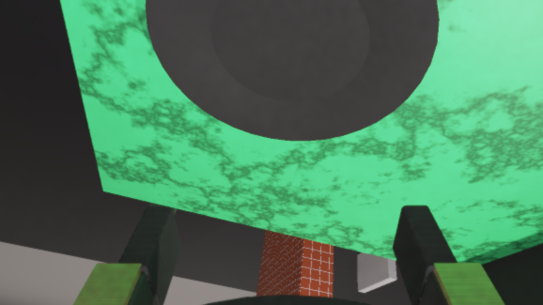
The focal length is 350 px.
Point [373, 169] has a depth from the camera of 0.497 metres.
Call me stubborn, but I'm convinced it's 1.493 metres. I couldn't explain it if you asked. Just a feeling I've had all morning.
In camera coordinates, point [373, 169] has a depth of 0.497 metres.
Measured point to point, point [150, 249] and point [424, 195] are 0.515 metres apart.
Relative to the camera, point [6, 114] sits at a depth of 1.962 metres.
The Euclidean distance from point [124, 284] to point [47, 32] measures 1.698 metres.
